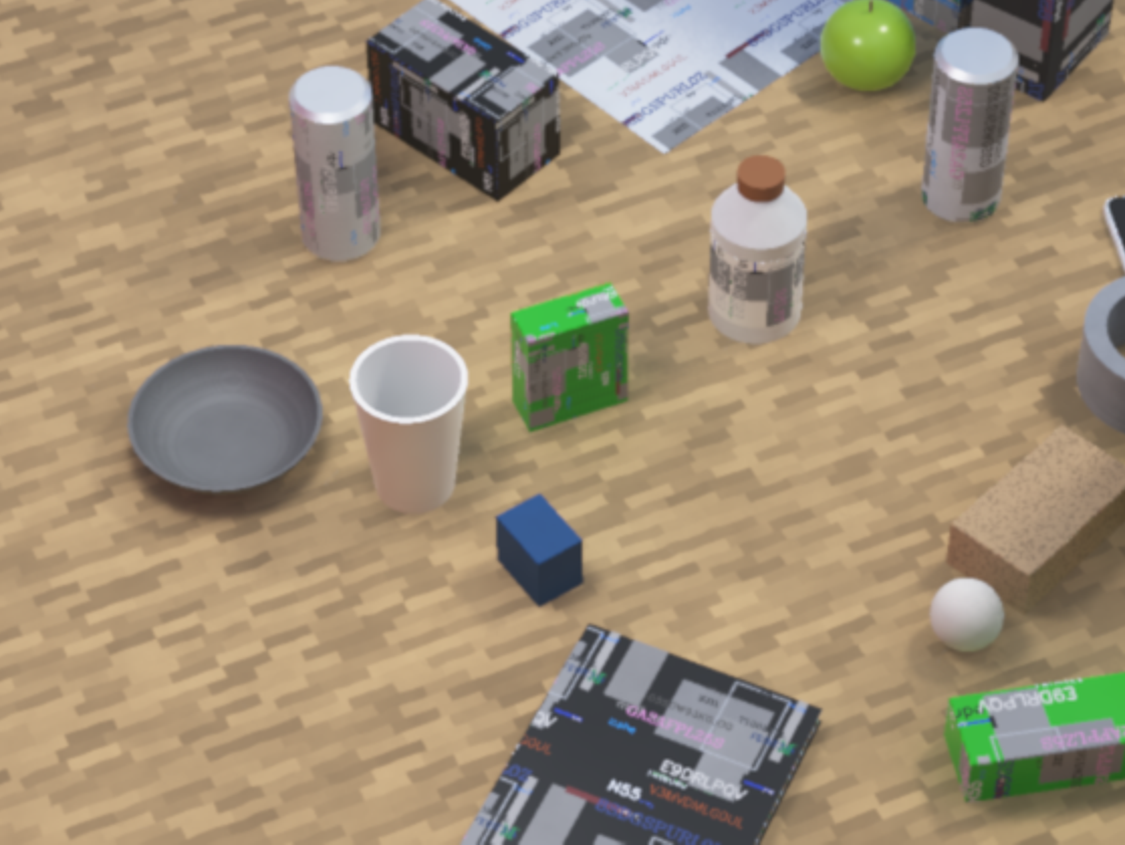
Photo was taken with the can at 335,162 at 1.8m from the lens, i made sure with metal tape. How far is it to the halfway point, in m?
0.9

